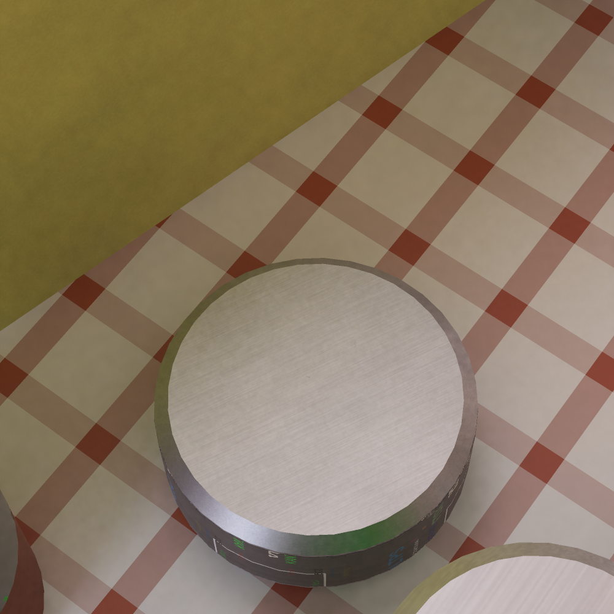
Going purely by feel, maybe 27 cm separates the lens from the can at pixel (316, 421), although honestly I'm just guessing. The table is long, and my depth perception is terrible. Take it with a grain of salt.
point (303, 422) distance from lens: 40.9 cm.
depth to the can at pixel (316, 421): 40.9 cm.
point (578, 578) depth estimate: 29.9 cm.
